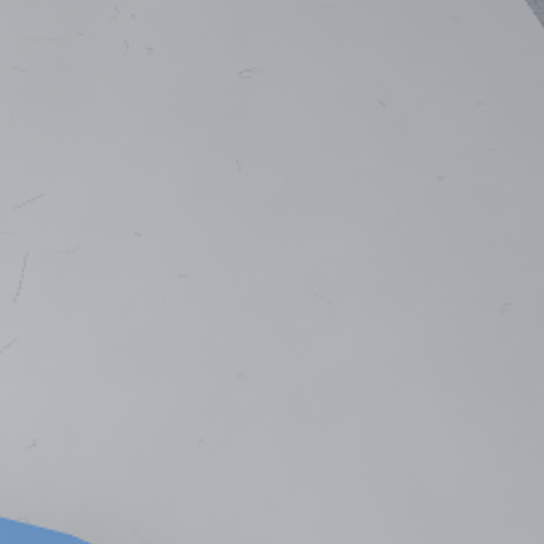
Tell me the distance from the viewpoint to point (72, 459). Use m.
0.242
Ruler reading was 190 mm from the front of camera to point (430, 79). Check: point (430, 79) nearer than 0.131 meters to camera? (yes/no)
no
